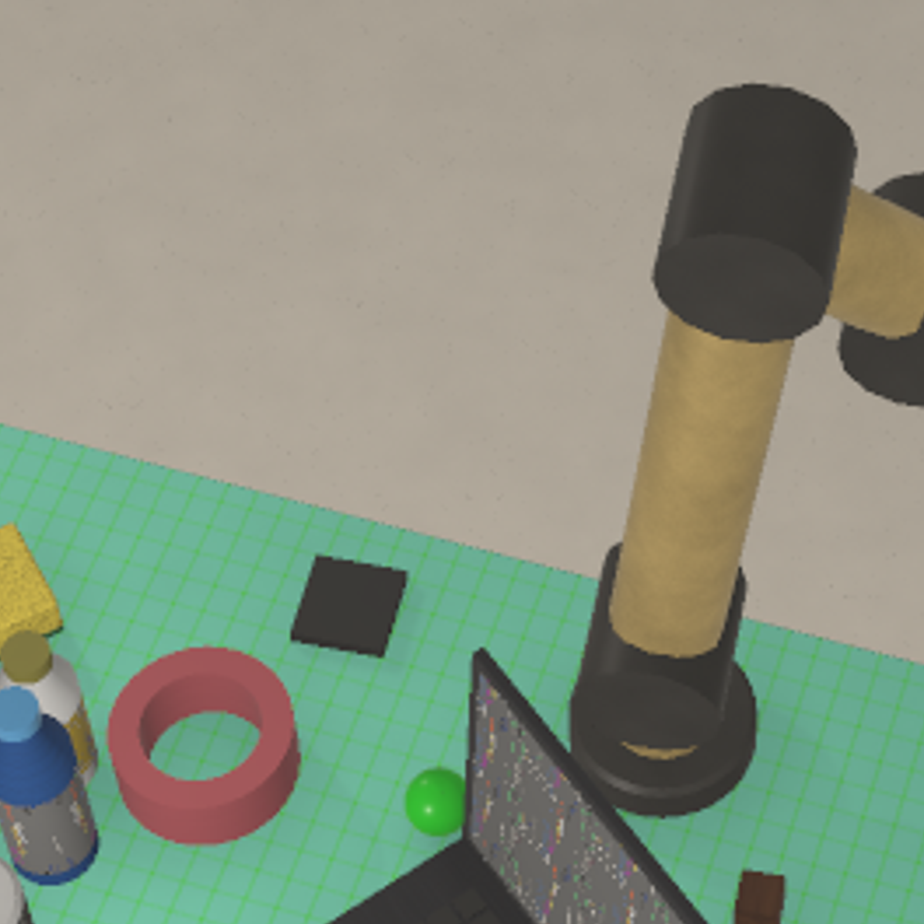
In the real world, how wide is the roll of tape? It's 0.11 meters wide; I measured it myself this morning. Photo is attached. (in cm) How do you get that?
Real size ≈ 11.0 cm (given)
Answer: 11.0 cm
